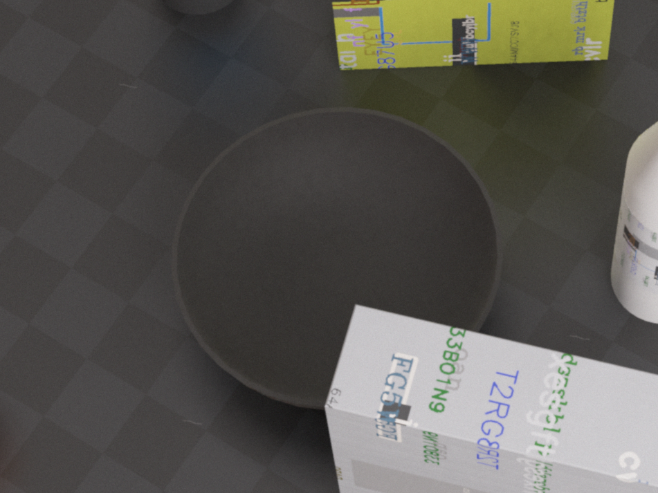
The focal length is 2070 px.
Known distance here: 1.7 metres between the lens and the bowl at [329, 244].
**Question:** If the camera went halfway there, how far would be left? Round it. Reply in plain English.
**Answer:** It works out to 0.85 metres.

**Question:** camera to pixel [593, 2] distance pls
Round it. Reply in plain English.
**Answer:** Relative to the camera, pixel [593, 2] sits at a depth of 1.68 metres.

